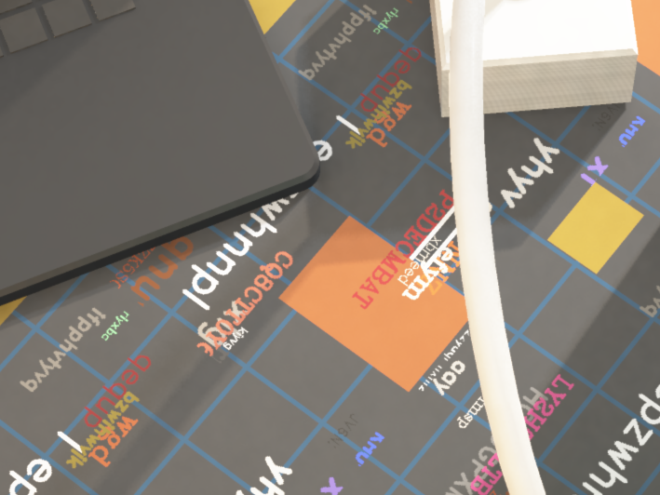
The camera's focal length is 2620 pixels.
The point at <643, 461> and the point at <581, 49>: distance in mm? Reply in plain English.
Roughly 162 mm in a straight line.
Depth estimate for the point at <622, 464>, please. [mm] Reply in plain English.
I'd say 1000 mm.
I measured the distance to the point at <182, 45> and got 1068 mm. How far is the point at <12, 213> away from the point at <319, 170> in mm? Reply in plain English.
Straight line: 123 mm.
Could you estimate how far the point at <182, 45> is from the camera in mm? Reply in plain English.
1068 mm, as you mentioned.
